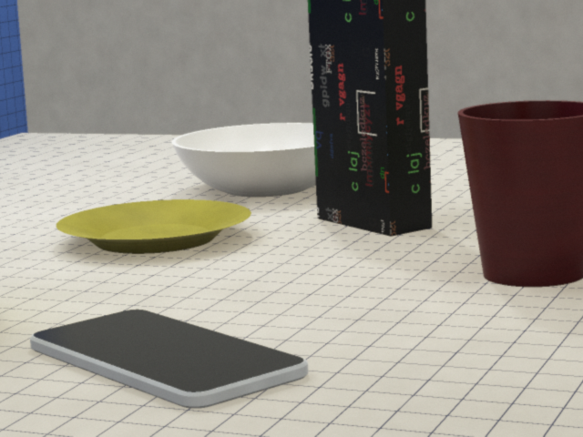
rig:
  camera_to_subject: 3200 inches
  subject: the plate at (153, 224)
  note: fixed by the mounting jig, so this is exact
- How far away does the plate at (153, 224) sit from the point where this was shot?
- I think there's been a mix-up: it looks like 44.9 inches, not 3200 inches.
